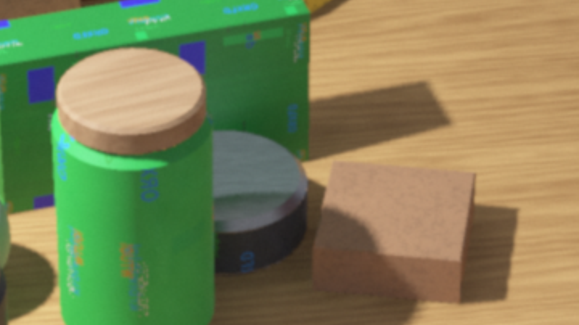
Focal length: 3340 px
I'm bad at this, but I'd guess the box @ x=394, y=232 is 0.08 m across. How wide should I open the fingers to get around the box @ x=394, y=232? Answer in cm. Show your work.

Distance ≈ 165.3 cm
Opposite edges: (319, 224), (468, 238)
Span in pixels = √((468 - 319)² + (238 - 224)²) = 150 px
Physical span = distance · span in pixels / focal length = 165.3 · 150 / 3340 = 7.4 cm
